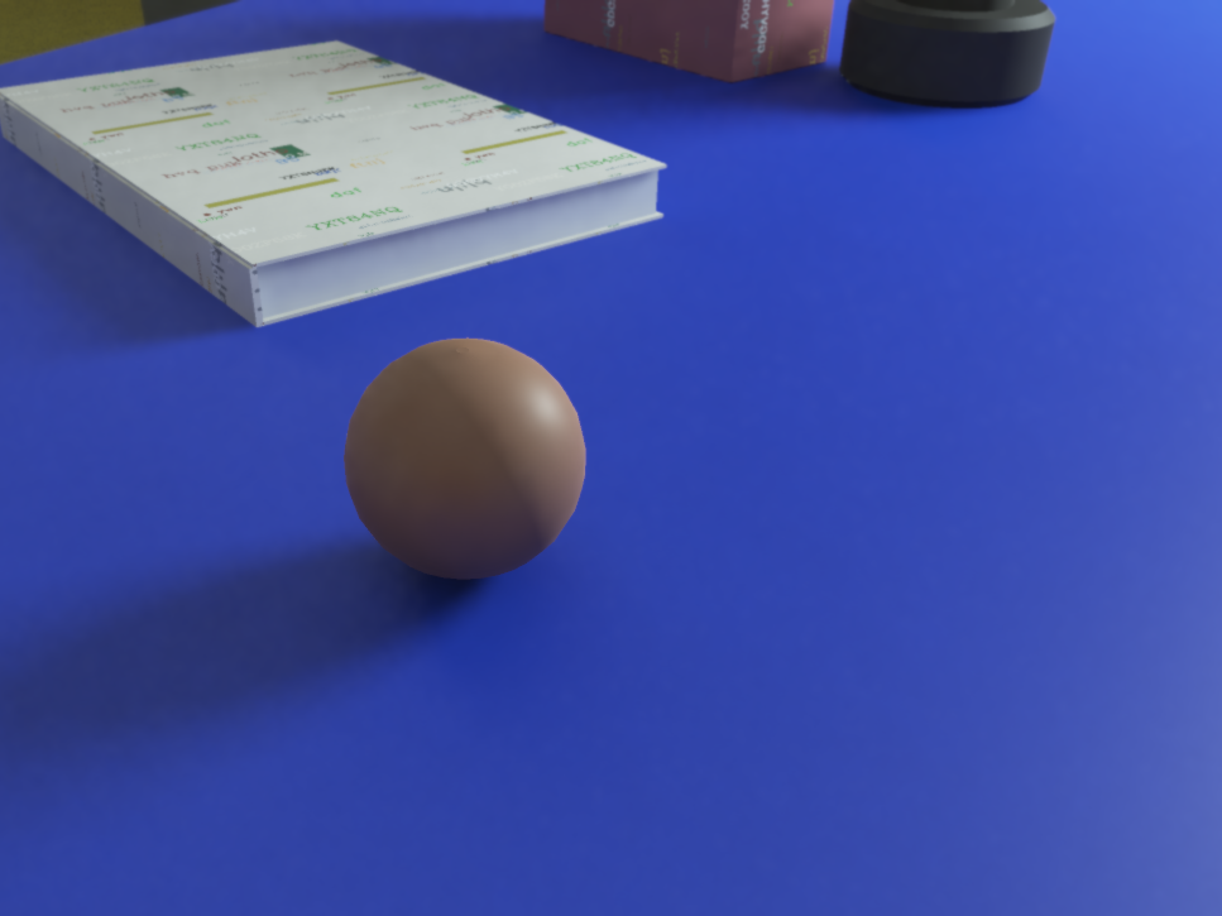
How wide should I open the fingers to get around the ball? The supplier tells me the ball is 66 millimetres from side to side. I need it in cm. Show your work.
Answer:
Real span = 6.6 cm (given)
Answer: 6.6 cm
